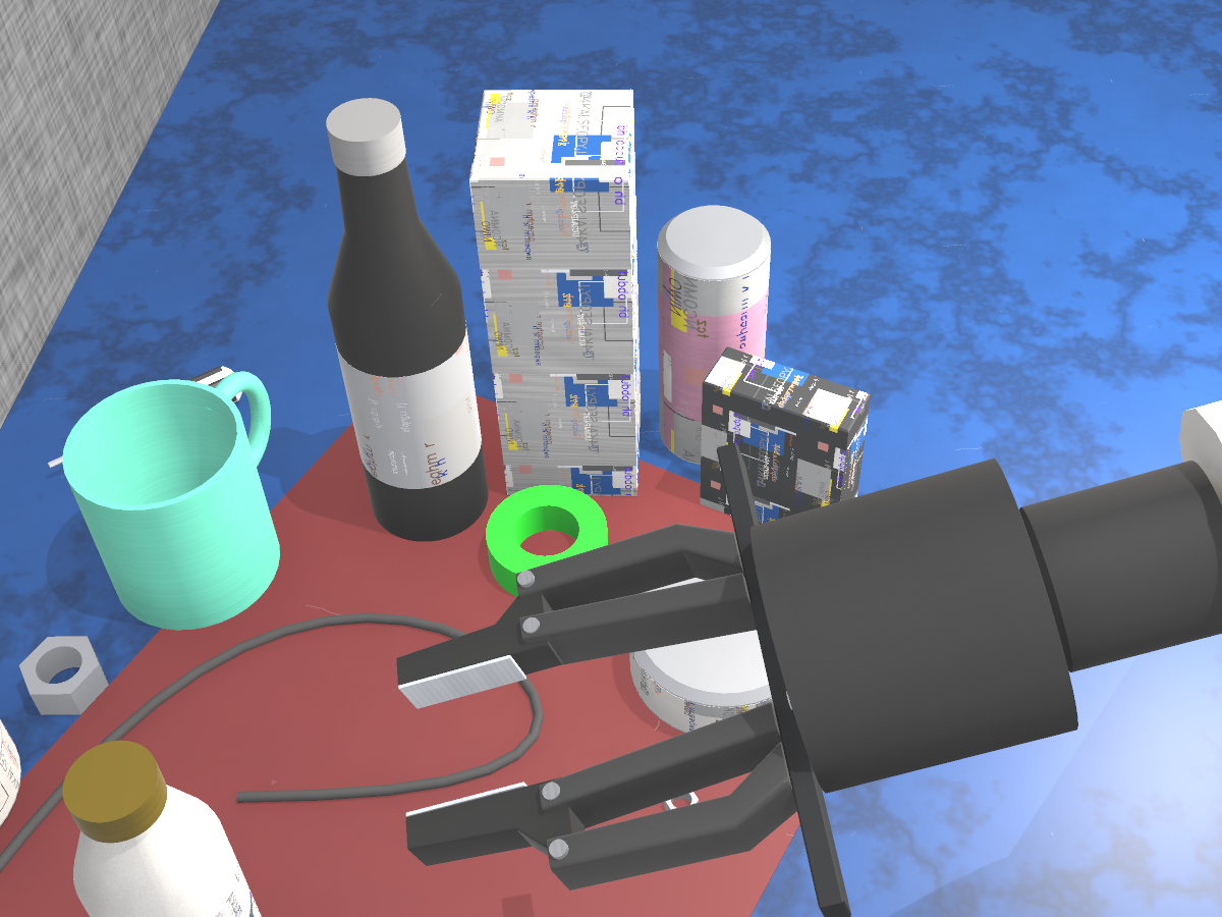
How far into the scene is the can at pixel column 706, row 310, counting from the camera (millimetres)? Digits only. 718
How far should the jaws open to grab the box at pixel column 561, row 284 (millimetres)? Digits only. 69
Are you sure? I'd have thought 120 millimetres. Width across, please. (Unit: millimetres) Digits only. 69
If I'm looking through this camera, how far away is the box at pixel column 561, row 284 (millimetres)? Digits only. 684
